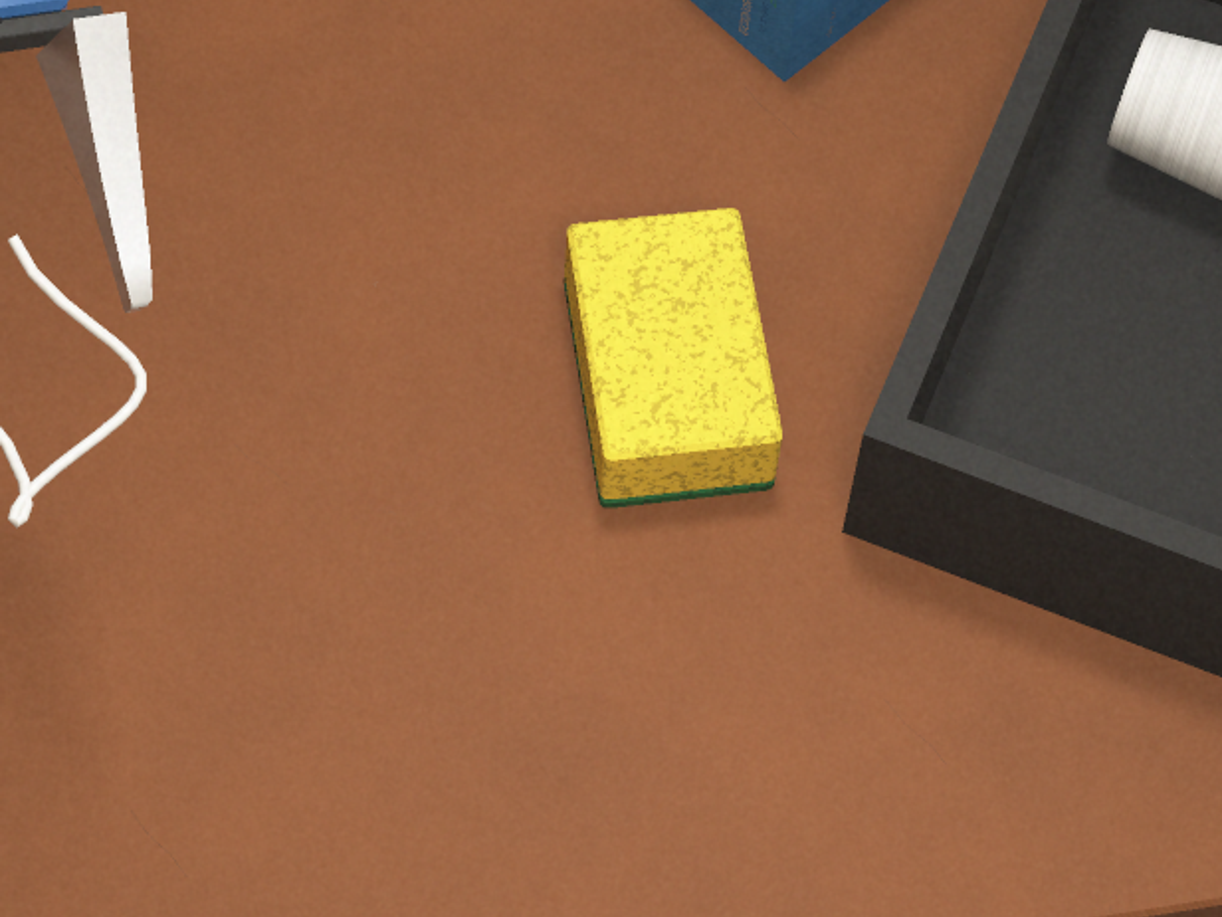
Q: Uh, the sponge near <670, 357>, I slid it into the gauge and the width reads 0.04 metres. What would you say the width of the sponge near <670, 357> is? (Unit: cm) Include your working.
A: Real span = 4.0 cm, as given
No estimate is needed, so the answer is 4.0 cm.
